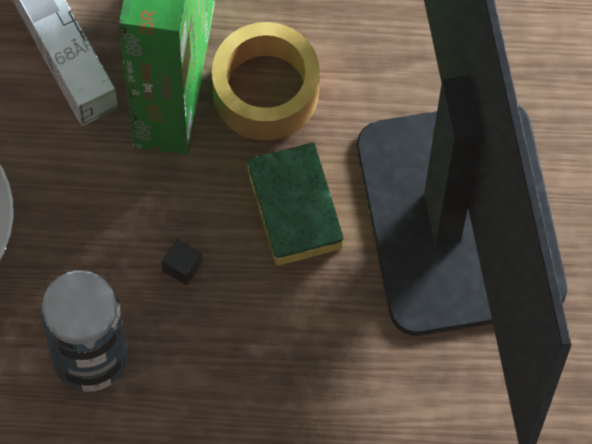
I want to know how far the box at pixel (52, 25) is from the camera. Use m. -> about 2.55 meters
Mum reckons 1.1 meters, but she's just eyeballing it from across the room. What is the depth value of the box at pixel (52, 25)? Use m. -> about 2.55 meters
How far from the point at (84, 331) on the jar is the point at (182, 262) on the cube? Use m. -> about 0.18 meters
